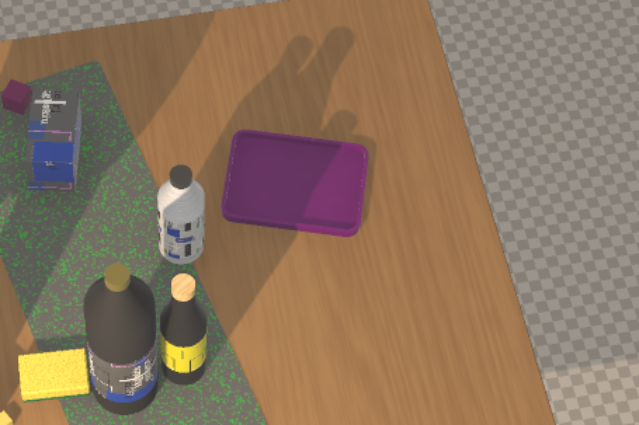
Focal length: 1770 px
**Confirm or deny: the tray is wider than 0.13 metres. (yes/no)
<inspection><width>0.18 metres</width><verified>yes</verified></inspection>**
yes

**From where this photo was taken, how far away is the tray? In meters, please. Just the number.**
2.32

